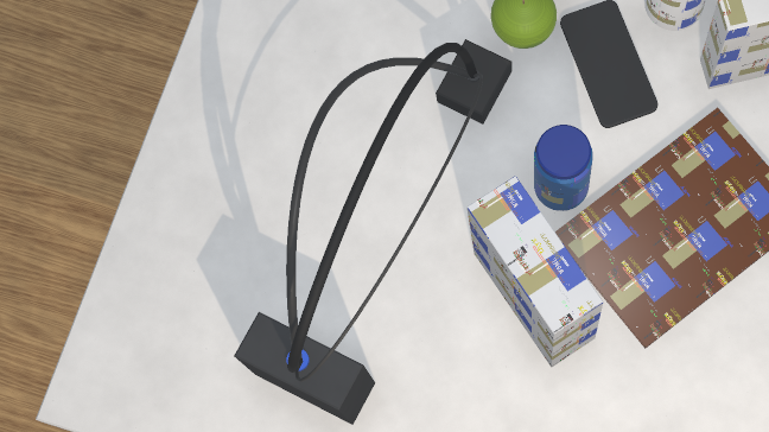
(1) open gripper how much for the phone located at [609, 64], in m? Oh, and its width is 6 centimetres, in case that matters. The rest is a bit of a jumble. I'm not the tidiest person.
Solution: 0.06 meters
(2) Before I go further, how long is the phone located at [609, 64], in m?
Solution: ~0.12 meters
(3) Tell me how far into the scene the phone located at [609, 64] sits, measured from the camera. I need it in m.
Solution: ~1.47 meters
